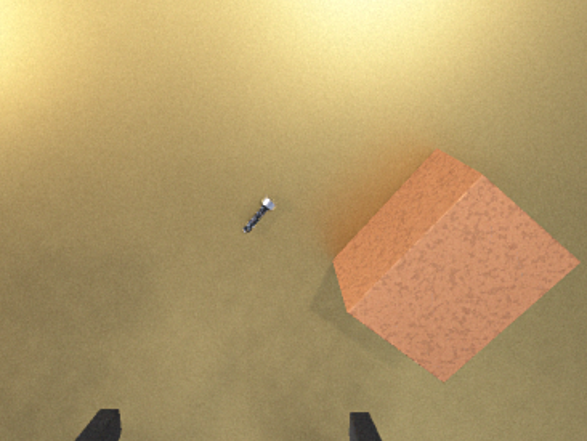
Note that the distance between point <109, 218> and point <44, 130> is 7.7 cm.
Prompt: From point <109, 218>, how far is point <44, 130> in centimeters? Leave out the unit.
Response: 7.7

